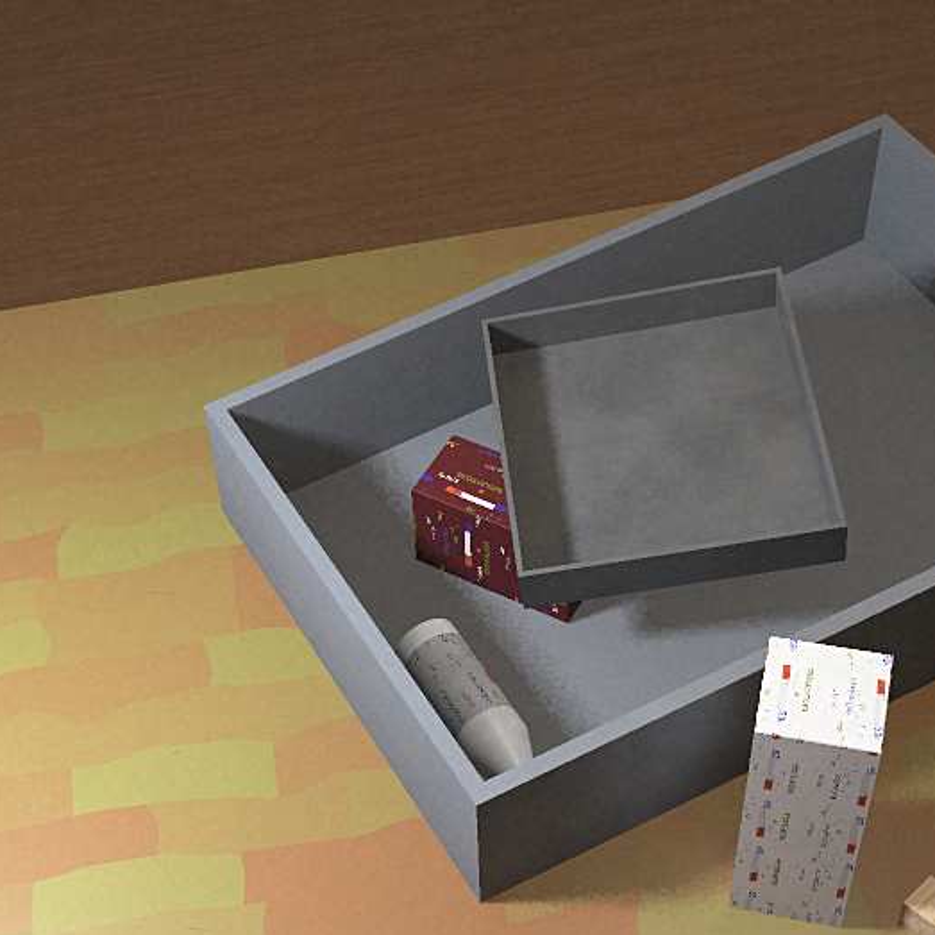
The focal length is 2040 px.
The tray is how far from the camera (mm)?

Maybe 1448 millimeters.

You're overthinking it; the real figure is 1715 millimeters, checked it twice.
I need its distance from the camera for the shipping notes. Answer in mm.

Using the given value, 1715 millimeters.

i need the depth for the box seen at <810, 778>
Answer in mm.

1409 millimeters from the camera.

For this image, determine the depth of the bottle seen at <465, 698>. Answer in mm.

1651 millimeters from the camera.

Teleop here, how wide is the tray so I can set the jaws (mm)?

259 millimeters wide.

